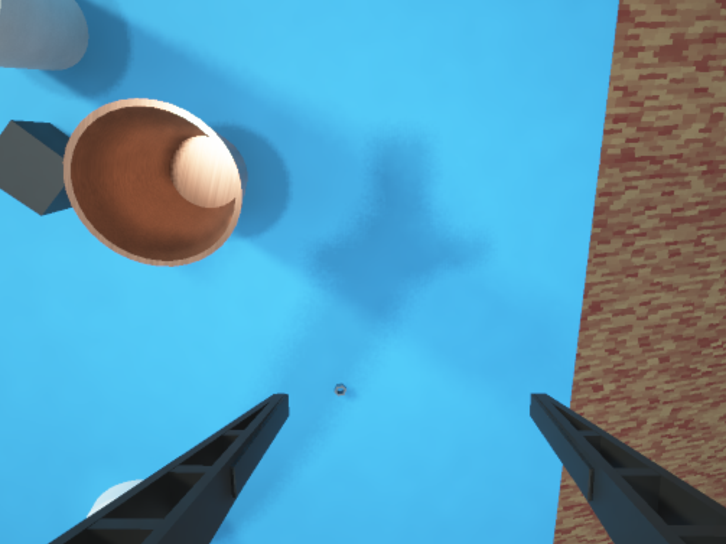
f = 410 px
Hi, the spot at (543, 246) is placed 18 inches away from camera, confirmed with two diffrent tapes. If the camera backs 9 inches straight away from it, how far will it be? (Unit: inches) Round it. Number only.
27
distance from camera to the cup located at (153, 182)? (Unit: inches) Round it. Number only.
14
